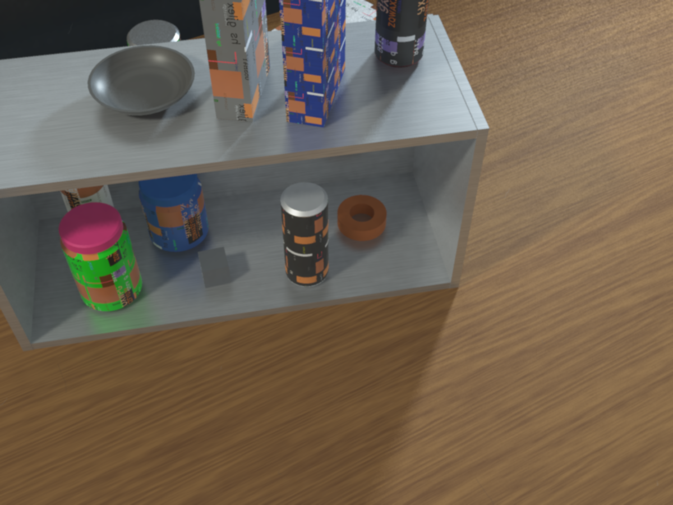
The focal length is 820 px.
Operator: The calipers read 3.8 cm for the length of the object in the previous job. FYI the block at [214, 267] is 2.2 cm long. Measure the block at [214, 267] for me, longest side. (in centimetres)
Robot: 2.2 cm
